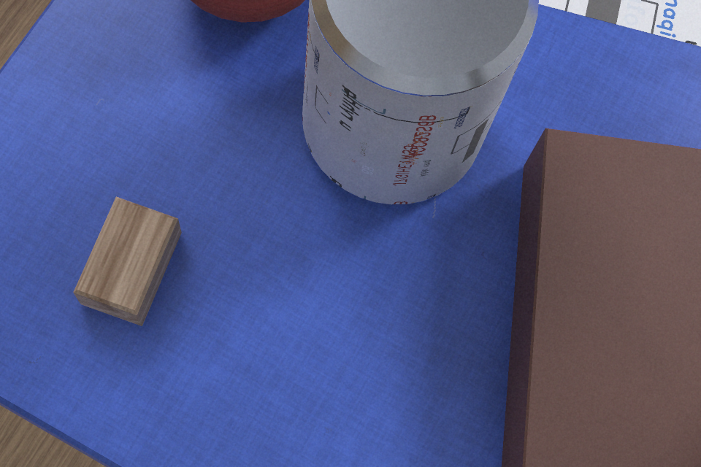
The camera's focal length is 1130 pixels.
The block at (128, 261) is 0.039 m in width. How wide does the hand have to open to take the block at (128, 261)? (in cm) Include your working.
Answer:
Physical size ≈ 3.9 cm (given)
So the width is 3.9 cm.
